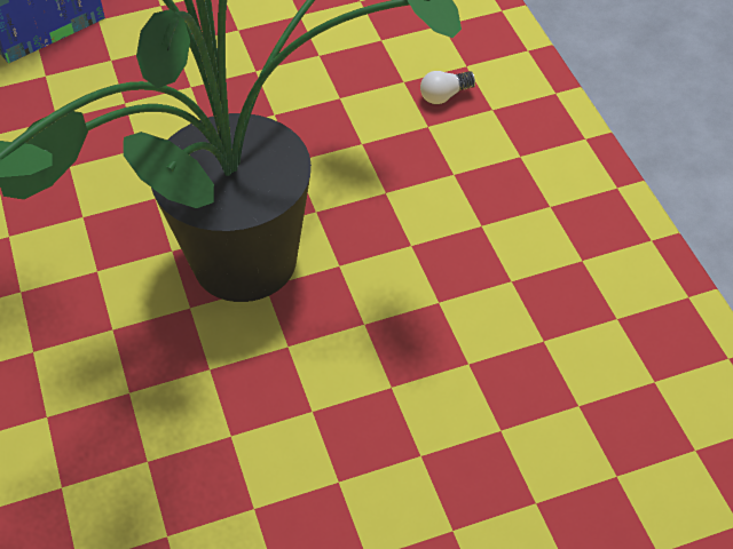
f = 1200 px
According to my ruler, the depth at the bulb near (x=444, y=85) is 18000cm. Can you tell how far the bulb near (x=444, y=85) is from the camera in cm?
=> Roughly 79.9cm. The 18000cm figure must have the wrong number or unit.
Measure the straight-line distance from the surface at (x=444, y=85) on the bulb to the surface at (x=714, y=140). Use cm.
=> Approx. 93.7cm
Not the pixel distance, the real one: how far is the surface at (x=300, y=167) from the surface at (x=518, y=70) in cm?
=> Approx. 23.4cm
